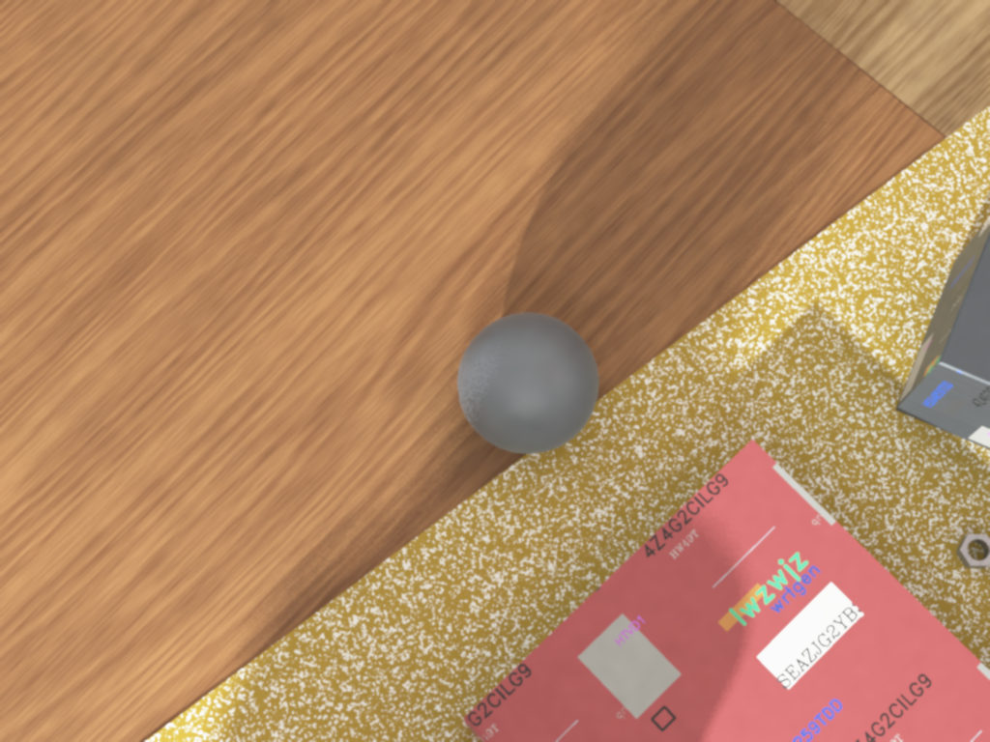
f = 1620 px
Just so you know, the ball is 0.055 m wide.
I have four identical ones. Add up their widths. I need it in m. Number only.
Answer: 0.22
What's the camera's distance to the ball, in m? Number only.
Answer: 0.614
